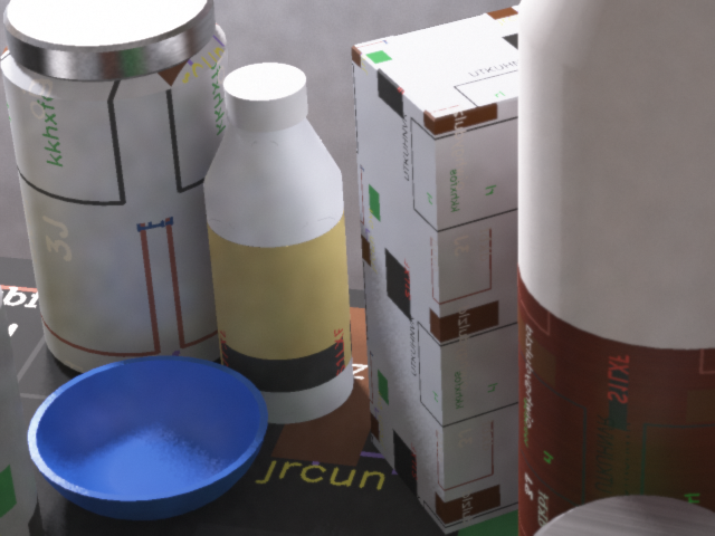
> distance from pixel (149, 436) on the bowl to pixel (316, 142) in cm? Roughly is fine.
13
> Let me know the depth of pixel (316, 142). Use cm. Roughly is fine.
71
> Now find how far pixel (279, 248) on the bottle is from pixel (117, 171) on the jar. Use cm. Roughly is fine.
7
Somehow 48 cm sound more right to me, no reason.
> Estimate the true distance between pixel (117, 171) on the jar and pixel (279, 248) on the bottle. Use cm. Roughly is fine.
7
